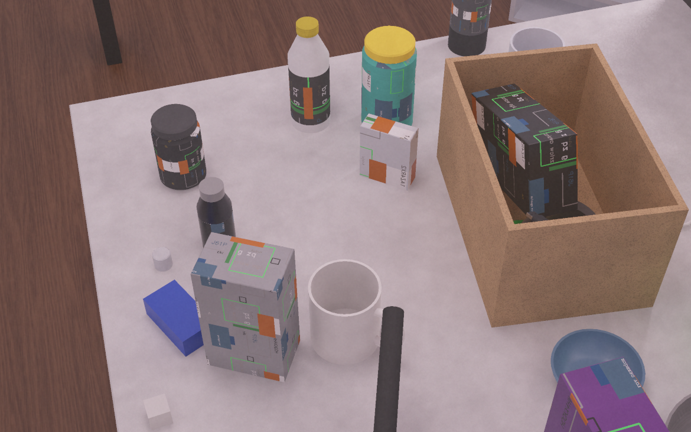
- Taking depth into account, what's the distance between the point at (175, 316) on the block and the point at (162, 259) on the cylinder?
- That's roughly 0.097 metres.
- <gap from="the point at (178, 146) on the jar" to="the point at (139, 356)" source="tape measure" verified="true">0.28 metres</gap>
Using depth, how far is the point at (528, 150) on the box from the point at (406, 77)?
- Straight line: 0.273 metres.
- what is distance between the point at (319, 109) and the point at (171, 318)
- 0.393 metres
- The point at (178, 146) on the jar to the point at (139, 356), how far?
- It comes to 0.28 metres.
